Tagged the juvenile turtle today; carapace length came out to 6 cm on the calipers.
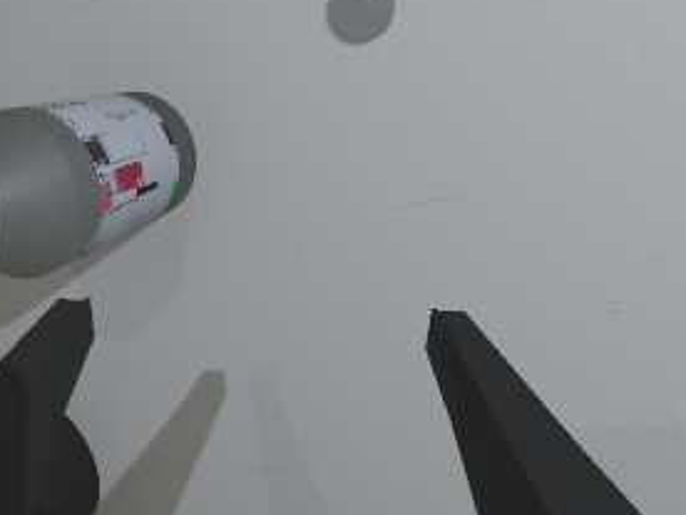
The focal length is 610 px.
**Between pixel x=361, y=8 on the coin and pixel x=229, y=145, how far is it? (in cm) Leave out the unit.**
7.1

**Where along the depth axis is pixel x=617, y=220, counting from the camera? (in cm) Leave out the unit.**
20.7

